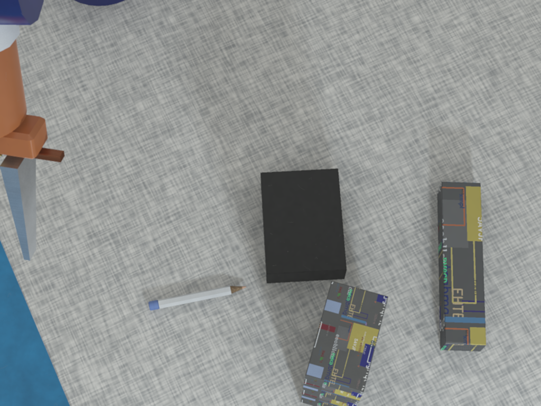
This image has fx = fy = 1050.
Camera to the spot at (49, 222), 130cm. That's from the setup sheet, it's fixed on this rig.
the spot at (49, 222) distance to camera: 130cm
